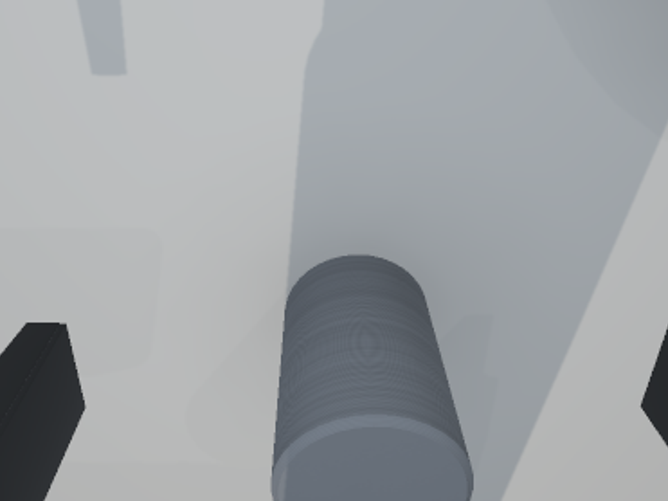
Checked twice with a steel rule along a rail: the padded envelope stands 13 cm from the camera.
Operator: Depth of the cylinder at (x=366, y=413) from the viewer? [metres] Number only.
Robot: 0.099
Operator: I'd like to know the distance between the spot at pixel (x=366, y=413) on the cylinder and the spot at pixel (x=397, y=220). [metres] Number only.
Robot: 0.054
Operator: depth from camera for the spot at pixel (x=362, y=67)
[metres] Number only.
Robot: 0.124
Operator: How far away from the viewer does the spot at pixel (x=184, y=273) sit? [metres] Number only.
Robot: 0.146
